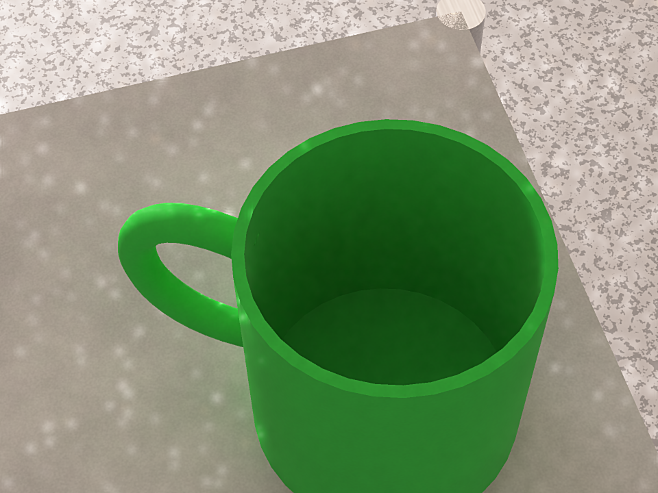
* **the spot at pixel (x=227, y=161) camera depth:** 41.8 cm
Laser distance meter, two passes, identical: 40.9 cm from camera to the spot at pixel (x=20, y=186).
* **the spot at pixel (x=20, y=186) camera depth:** 40.9 cm
